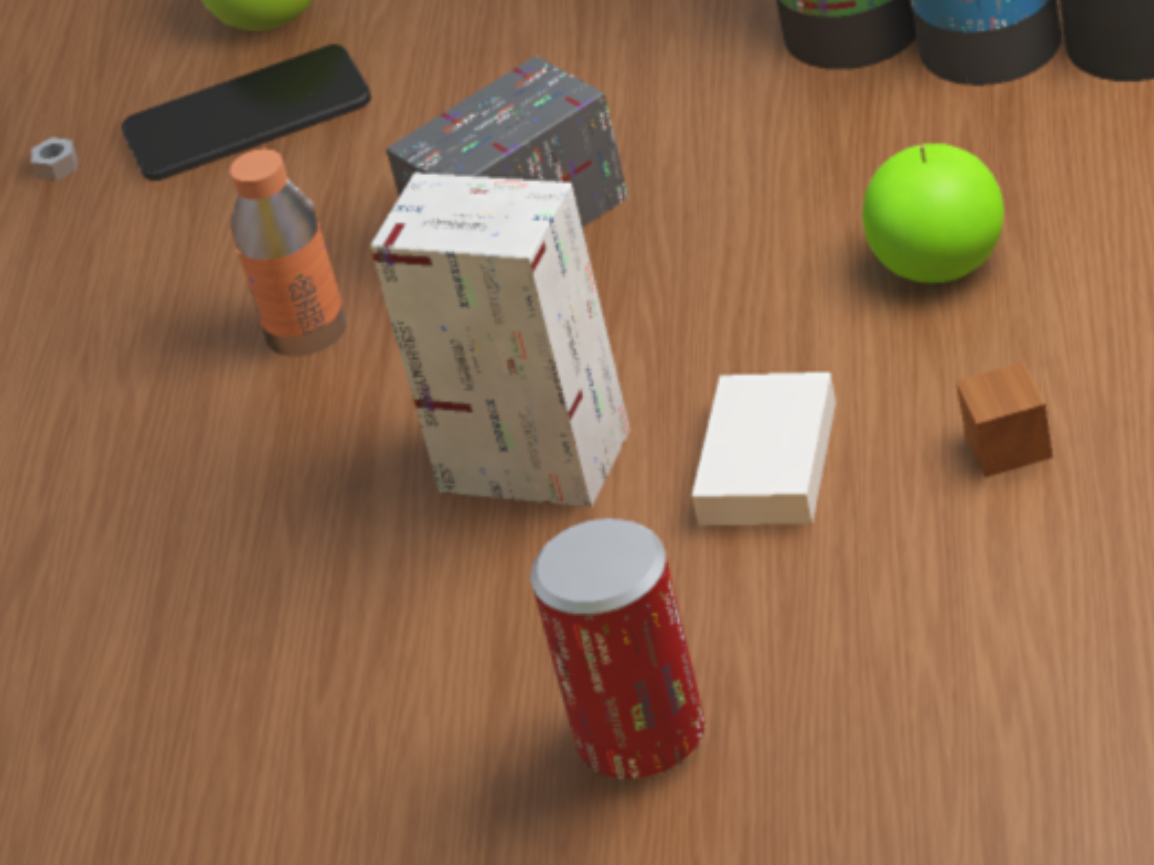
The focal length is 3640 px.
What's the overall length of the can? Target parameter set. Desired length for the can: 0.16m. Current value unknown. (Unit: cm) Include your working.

Distance ≈ 177.7 cm
Edge pixels: (586, 522), (650, 774)
Size in the image = √((650 − 586)² + (774 − 522)²) = 260 px
Actual size = distance × size in the image ÷ focal length = 177.7 × 260 ÷ 3640 = 12.7 cm
